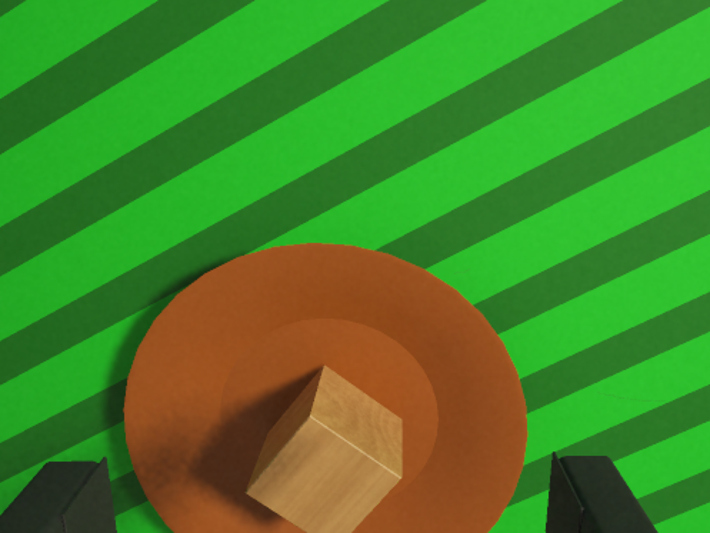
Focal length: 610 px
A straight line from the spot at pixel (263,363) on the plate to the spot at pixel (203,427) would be 4.9 centimetres long.
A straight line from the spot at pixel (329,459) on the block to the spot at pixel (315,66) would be 17.5 centimetres long.
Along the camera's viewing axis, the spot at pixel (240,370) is 31.9 centimetres out.
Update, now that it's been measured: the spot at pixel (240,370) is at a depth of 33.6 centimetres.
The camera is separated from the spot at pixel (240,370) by 33.6 centimetres.
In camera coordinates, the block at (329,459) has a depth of 28.6 centimetres.
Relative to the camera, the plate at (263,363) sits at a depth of 33.4 centimetres.
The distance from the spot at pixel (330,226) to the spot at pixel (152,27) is 12.5 centimetres.
